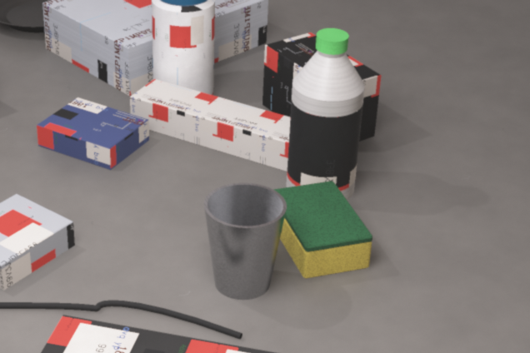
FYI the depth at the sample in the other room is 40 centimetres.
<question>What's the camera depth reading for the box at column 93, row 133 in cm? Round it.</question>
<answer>119</answer>
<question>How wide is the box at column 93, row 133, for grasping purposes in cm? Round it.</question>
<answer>10</answer>
